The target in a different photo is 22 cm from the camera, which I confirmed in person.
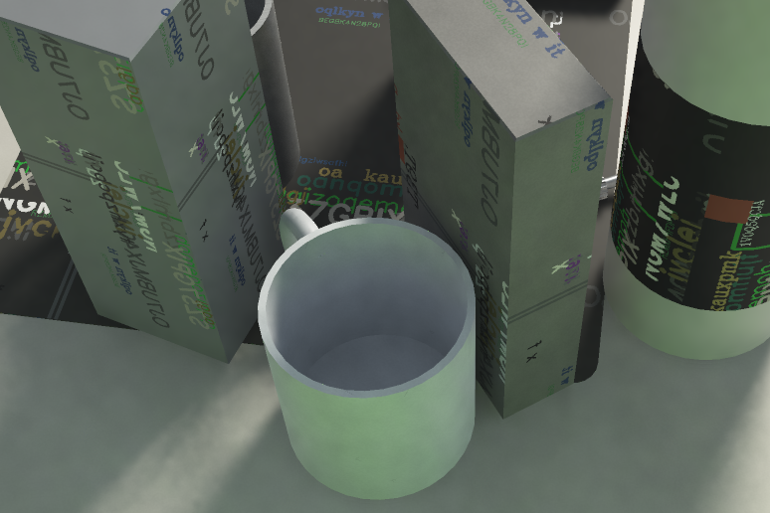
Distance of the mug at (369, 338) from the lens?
approx. 54.2 cm
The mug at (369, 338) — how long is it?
approx. 11.7 cm
